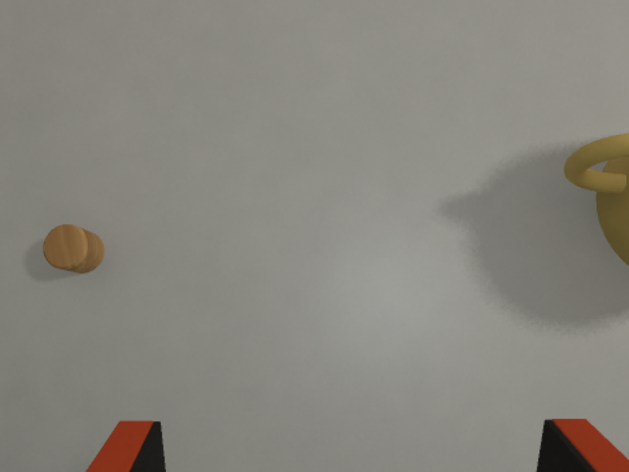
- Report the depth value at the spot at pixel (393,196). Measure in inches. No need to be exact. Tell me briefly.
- Estimated at 10 in.
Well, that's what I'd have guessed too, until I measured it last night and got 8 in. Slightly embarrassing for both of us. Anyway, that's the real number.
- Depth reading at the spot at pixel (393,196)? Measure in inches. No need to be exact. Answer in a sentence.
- The camera is 8 in from the spot at pixel (393,196).
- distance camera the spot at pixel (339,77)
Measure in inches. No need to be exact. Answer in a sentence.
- That's 8 in.
